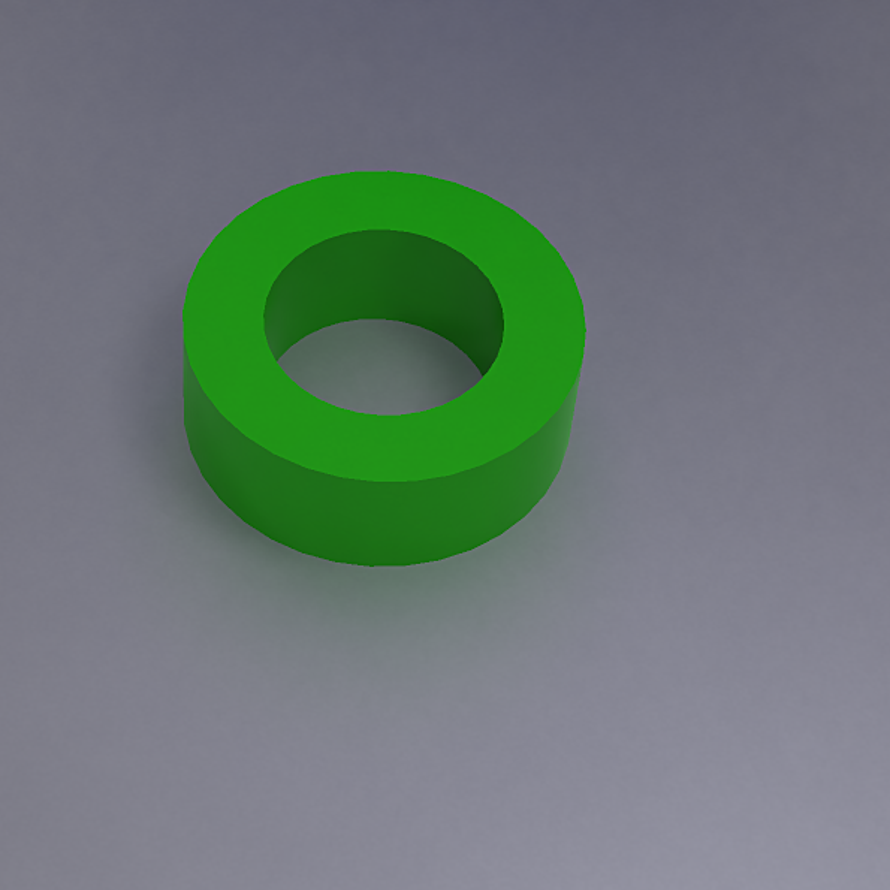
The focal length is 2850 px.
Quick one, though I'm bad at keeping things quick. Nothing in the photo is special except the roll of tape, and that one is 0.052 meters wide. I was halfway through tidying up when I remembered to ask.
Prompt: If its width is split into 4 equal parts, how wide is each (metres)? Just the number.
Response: 0.013

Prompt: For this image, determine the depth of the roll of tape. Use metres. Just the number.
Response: 0.396

